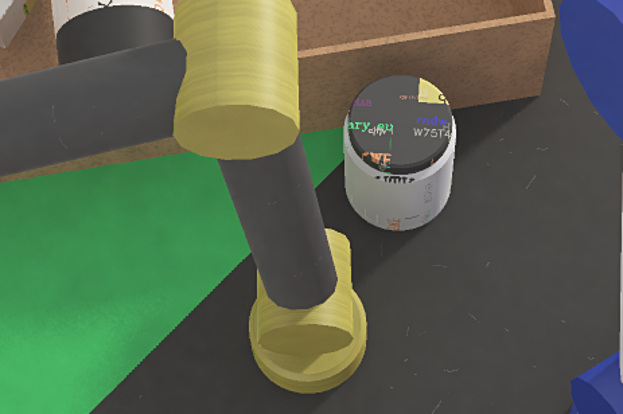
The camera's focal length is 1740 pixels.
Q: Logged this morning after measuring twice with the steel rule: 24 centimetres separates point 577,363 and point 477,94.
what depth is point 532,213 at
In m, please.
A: 1.43 meters
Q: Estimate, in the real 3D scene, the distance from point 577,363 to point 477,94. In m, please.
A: 0.24 meters
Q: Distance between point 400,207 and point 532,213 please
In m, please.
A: 0.12 meters
